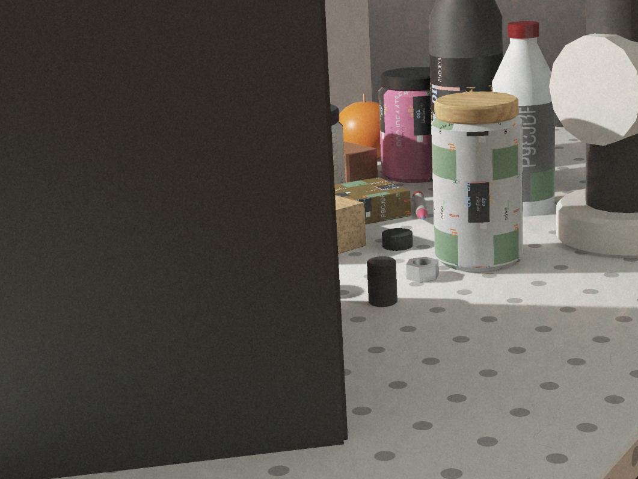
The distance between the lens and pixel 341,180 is 1255 millimetres.
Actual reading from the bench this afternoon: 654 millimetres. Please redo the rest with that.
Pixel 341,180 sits 654 millimetres from the camera.
